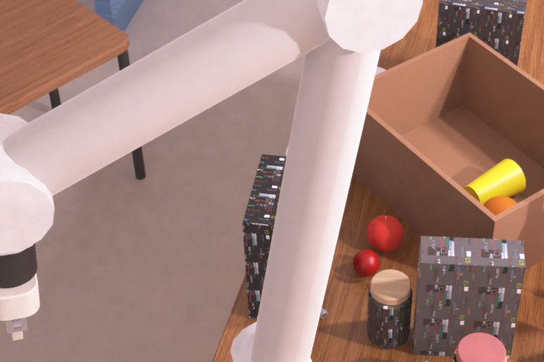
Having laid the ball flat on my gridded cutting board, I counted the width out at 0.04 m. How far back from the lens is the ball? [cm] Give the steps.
Actual span ~ 4.0 cm (given)
Edges: (352, 263), (379, 263)
Span in pixels = 379 - 352 = 27 px
Focal length ~ 1130 px
Depth = focal length * actual span / span in pixels = 1130 * 4.0 / 27 = 167.4 cm
